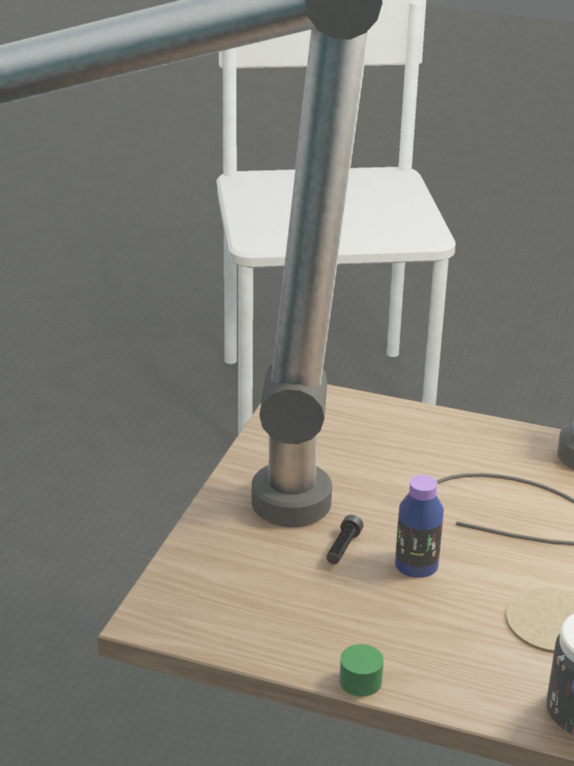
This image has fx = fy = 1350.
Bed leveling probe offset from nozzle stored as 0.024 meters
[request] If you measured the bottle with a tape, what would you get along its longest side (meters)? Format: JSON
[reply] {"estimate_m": 0.12}
